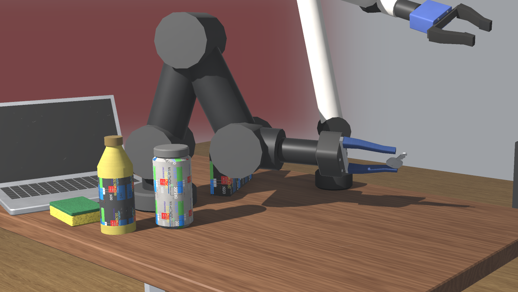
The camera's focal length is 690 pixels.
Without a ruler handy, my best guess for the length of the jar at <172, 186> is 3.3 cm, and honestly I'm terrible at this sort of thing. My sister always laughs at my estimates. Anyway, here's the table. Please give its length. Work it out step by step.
Depth ≈ 115.3 cm
Edge pixels: (171, 144), (175, 228)
Apparent size = √((175 − 171)² + (228 − 144)²) = 84 px
True size = depth × apparent size ÷ focal length = 115.3 × 84 ÷ 690 = 14.0 cm
